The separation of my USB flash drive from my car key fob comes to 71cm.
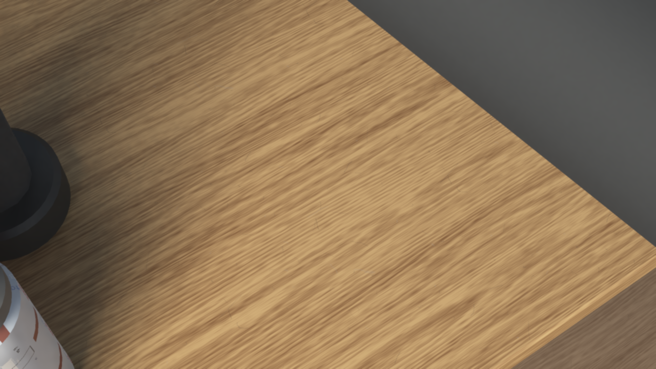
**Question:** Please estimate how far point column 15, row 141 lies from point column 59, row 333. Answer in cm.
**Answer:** 12.5cm

